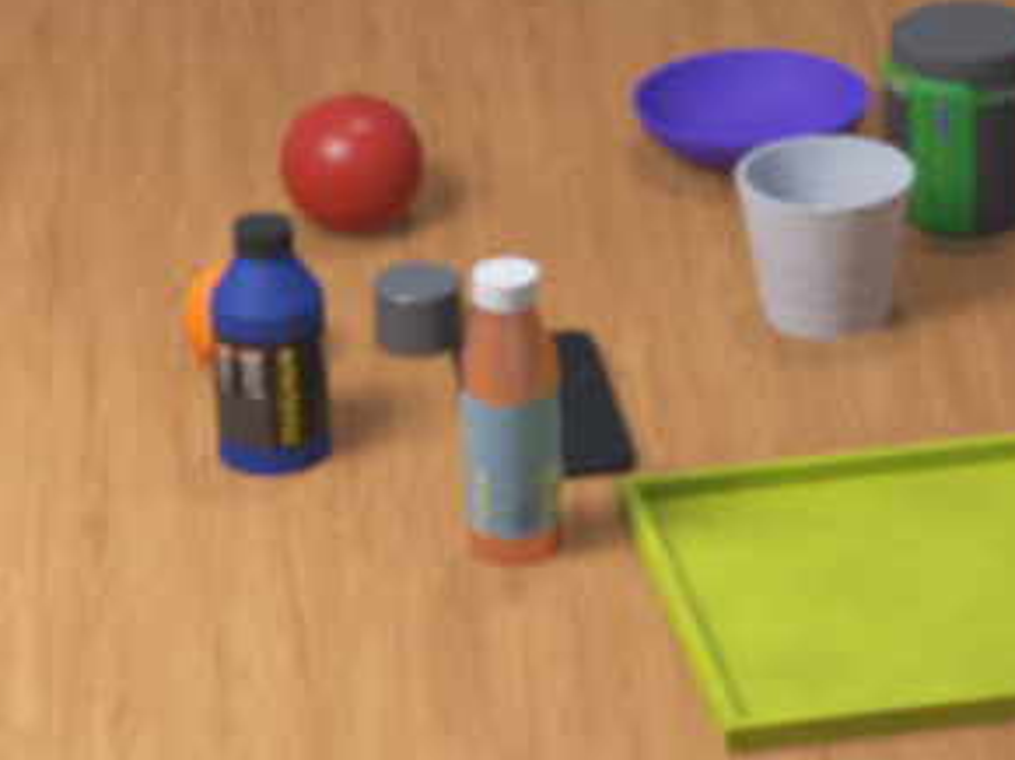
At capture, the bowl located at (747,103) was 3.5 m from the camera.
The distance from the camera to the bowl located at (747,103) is 3.5 m.
